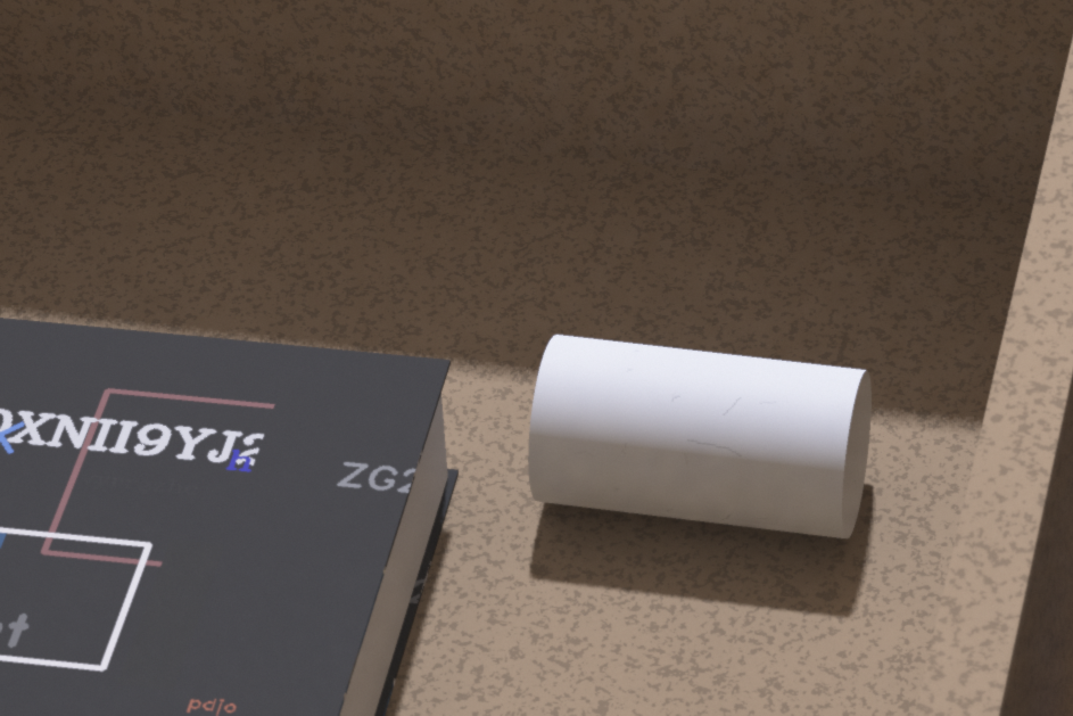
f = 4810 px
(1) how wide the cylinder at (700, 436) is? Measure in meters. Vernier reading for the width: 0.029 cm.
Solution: 0.029 cm can't be right. It looks like about 0.029 meters.
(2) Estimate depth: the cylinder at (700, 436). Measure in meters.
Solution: 0.829 meters
